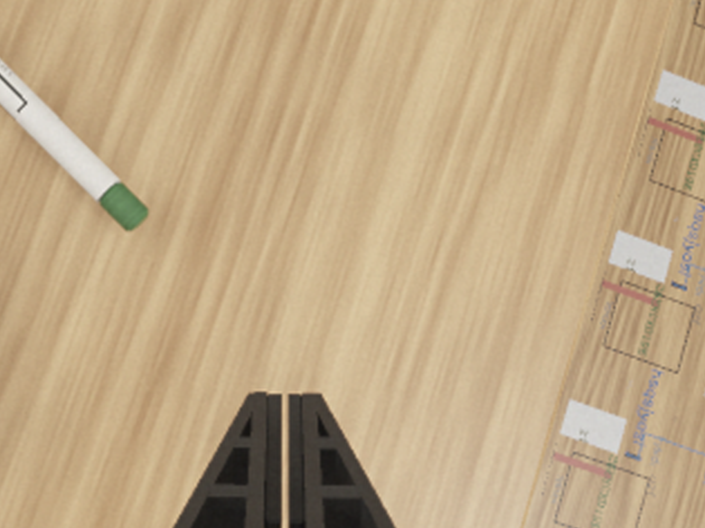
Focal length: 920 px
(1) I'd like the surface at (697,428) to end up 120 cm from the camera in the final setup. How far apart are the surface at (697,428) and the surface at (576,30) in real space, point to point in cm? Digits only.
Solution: 85
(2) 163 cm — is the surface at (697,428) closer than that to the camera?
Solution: yes
